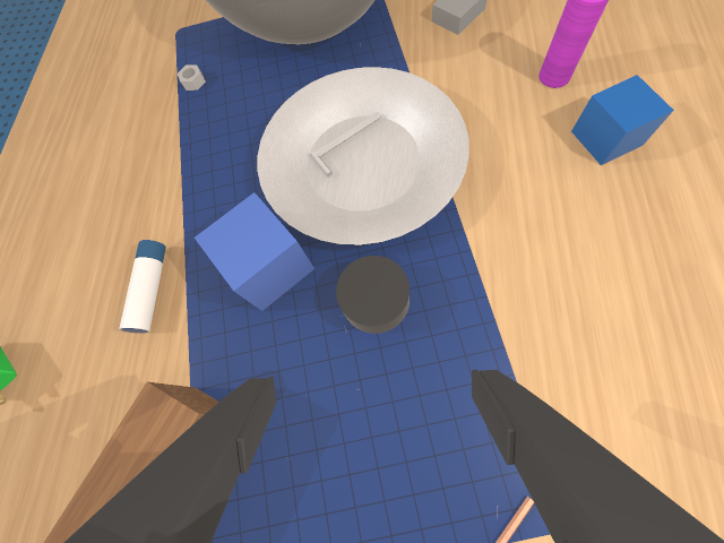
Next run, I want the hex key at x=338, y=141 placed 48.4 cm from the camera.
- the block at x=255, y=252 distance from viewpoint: 23.1 cm
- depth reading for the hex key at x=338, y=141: 30 cm
